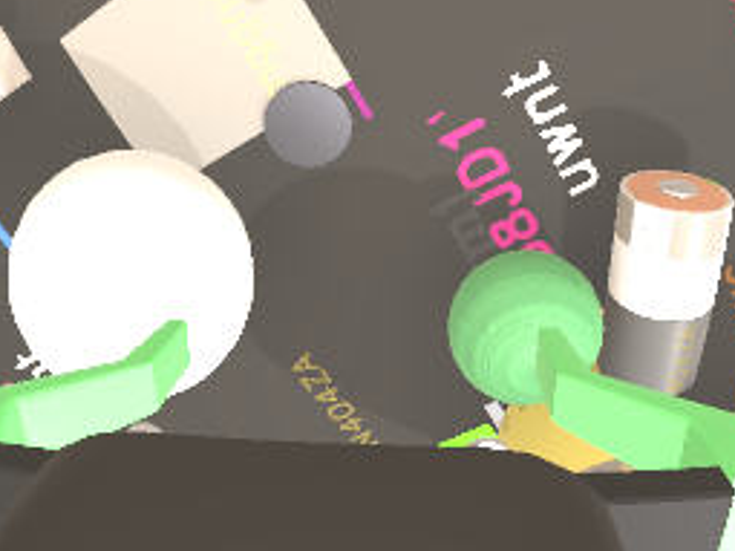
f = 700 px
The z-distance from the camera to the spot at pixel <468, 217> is 206 millimetres.
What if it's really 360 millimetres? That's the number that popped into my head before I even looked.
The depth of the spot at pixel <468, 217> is 206 millimetres.
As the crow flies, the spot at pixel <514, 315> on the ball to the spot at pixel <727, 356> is 107 millimetres.
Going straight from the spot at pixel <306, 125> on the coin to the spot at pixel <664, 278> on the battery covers 107 millimetres.
